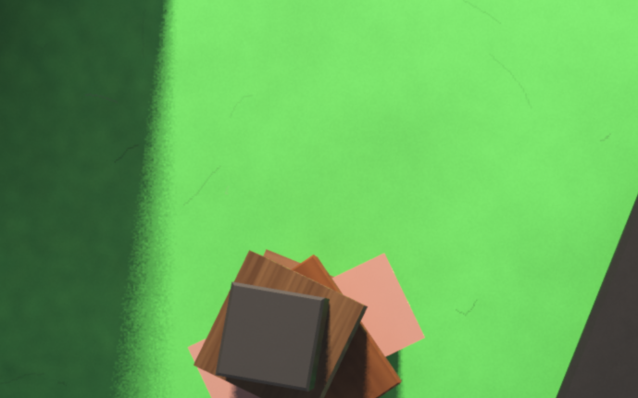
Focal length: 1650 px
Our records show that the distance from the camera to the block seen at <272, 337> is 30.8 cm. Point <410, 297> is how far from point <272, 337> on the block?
12.2 cm
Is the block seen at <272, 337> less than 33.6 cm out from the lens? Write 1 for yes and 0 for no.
1
